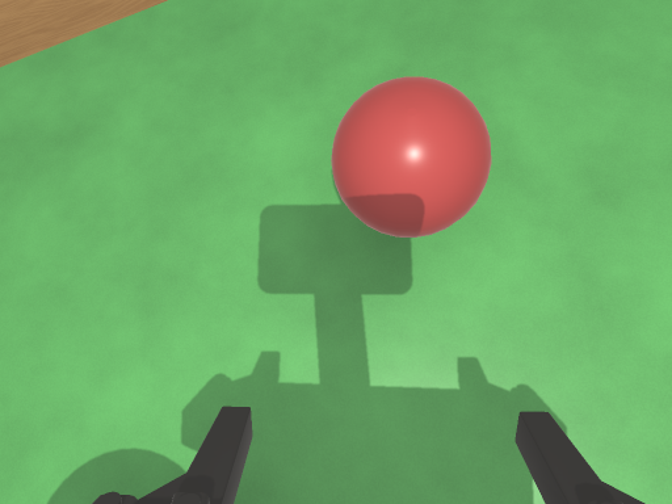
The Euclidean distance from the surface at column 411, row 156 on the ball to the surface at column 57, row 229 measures 7.7 in.
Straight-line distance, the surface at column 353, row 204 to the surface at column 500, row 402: 4.1 in.
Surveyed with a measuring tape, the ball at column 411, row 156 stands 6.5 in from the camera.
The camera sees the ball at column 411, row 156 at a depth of 6.5 in.
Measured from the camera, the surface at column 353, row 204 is 7.4 in away.
